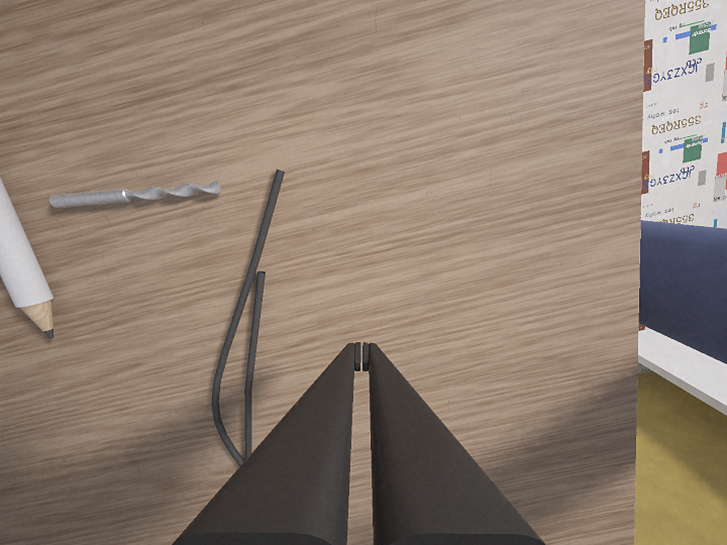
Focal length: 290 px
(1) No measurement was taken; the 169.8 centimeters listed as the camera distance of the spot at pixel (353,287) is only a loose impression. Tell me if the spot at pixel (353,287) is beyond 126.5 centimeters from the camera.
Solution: Nope
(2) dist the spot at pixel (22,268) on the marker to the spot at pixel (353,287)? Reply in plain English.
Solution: Straight-line distance, the spot at pixel (22,268) on the marker to the spot at pixel (353,287): 16.6 centimeters.
